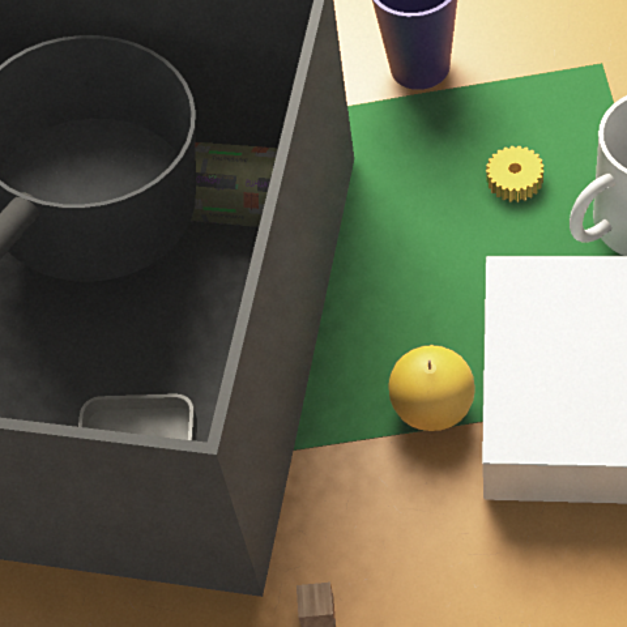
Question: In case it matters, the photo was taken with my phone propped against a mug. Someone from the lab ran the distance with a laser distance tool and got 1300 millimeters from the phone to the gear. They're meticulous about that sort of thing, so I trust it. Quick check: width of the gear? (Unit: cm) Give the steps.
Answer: Depth: about 130.0 cm (your figure)
Opposite edges: (487, 174), (542, 174)
Size in the image = 542 - 487 = 55 px
Focal length: about 1620 px
Actual size = depth * size in the image / focal length = 130.0 * 55 / 1620 = 4.4 cm
